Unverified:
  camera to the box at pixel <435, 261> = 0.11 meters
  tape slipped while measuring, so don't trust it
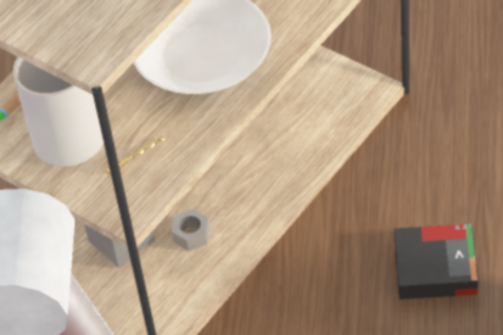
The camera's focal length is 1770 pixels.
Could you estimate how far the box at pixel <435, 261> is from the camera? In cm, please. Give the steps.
Real size ~ 8.5 cm
Edge pixels: (395, 264), (476, 259)
Apparent size = sqrt((476 - 395)**2 + (264 - 259)**2) = 81 px
Depth = focal length * real size / apparent size = 1770 * 8.5 / 81 = 185.7 cm
